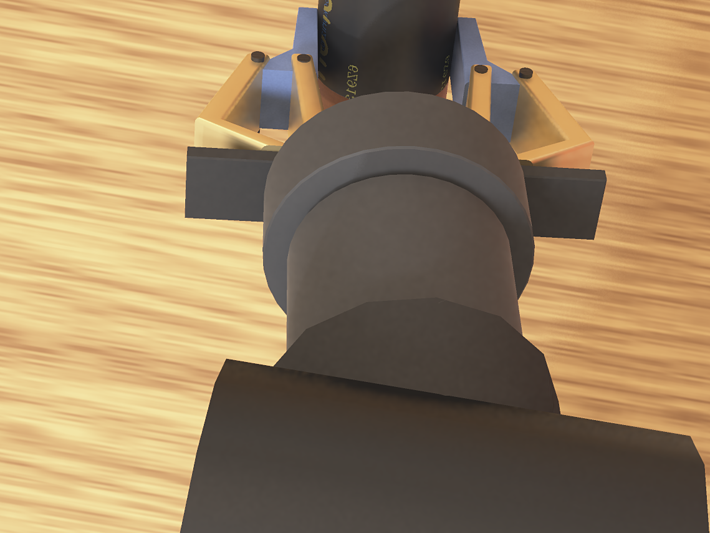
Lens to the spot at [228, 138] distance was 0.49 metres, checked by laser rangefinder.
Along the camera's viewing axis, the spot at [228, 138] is 0.49 metres out.
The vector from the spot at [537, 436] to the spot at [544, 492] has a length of 0.016 metres.
